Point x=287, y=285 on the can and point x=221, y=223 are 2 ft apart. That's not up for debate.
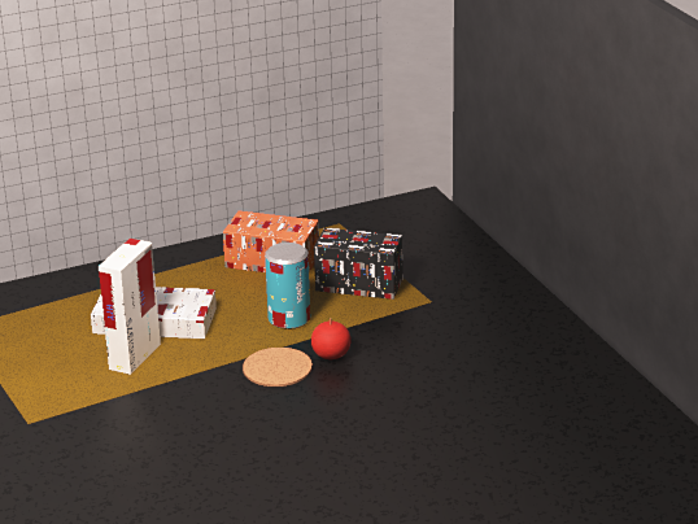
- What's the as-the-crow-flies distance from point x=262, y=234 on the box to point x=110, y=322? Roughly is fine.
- Straight line: 1 ft.
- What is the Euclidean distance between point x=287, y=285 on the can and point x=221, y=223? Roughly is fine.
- According to the information above, 2 ft.
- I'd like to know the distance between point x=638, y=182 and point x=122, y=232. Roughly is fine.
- I get 3 ft.
